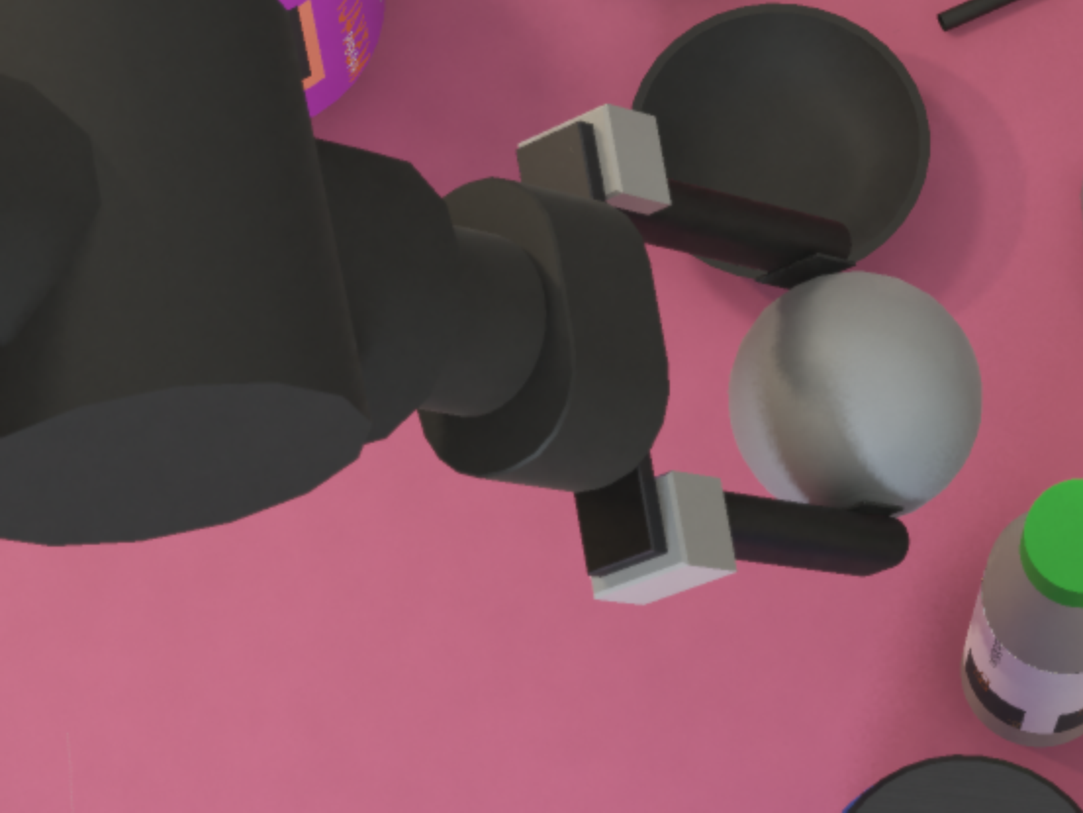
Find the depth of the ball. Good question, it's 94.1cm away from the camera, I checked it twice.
94.1cm
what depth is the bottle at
94cm
